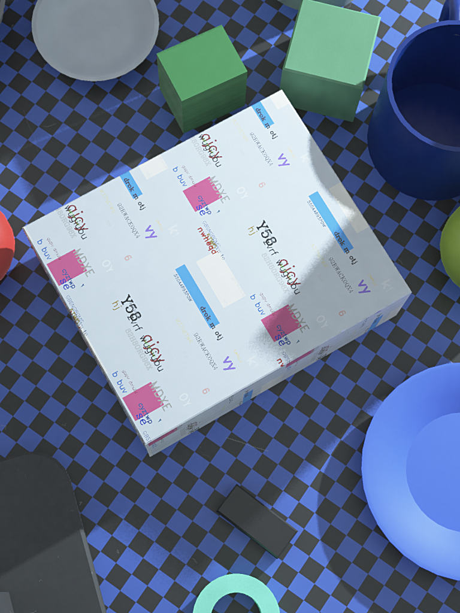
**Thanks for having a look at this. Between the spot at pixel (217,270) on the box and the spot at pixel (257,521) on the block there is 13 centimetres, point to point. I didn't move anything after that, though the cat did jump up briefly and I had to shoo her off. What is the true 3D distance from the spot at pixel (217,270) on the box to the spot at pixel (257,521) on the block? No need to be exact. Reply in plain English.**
The segment joining the spot at pixel (217,270) on the box and the spot at pixel (257,521) on the block has a length of 13 centimetres.

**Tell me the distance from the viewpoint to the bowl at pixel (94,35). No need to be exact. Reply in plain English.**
In camera coordinates, the bowl at pixel (94,35) has a depth of 64 centimetres.

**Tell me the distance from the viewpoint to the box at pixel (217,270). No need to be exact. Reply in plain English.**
The distance from the camera to the box at pixel (217,270) is 56 centimetres.

